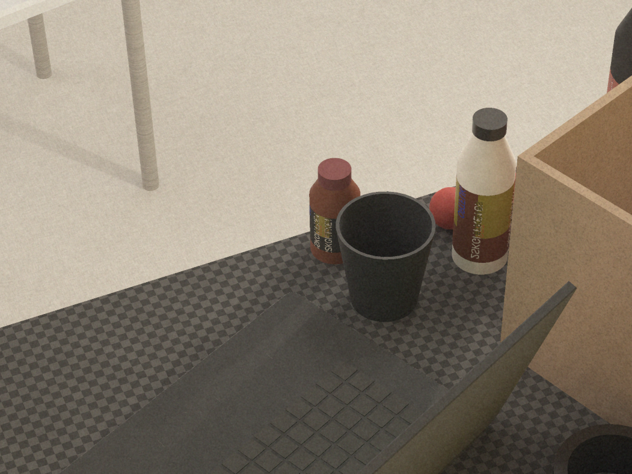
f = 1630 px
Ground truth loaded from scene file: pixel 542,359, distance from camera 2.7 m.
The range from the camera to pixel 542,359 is 2.7 m.
